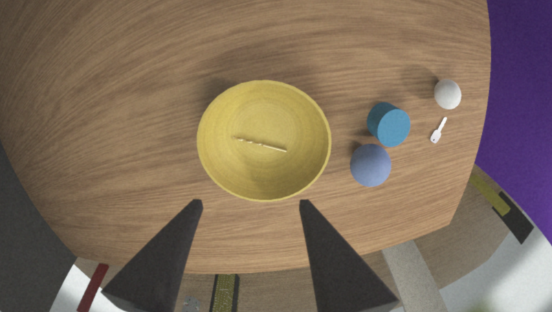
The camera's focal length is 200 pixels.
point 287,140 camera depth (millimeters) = 258
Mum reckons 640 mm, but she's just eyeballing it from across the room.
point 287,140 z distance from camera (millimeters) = 258
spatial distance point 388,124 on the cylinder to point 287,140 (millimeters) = 128
